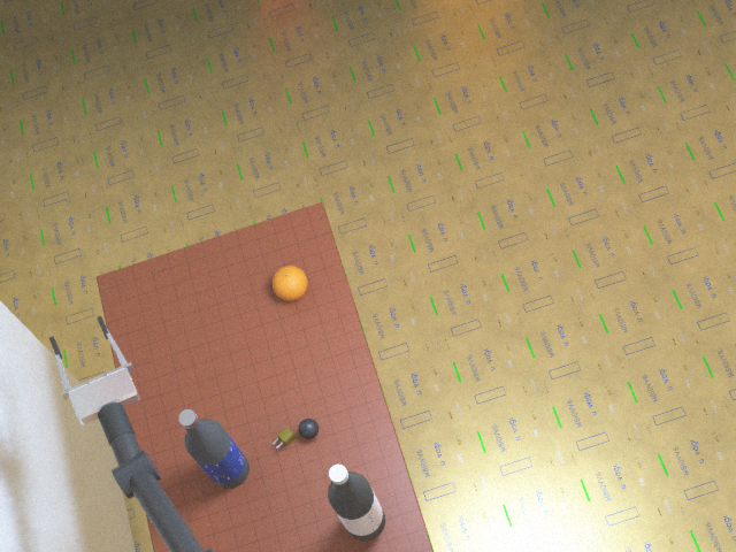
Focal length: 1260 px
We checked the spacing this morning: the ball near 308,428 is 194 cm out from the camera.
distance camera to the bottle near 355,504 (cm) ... 174
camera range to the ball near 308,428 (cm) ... 194
